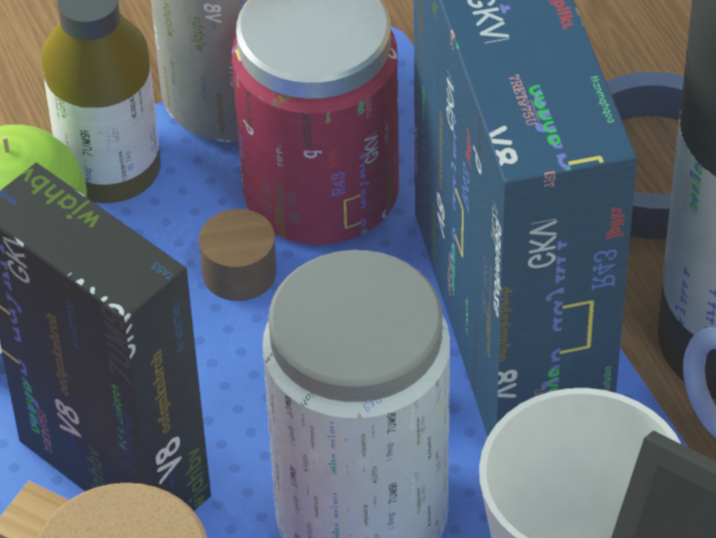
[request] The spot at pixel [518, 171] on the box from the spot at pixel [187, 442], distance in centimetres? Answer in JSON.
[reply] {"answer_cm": 21.3}
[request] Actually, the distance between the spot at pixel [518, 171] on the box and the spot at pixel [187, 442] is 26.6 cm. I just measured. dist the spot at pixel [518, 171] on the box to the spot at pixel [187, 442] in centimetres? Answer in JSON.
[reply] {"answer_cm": 26.6}
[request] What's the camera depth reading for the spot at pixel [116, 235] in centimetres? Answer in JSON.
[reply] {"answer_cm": 148.3}
